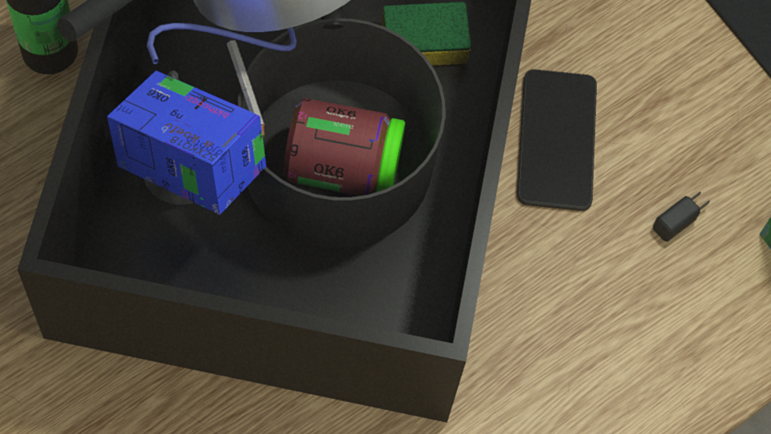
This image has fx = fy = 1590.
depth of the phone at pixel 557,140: 1.64 meters
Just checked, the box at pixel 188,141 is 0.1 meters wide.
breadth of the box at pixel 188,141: 0.1 meters
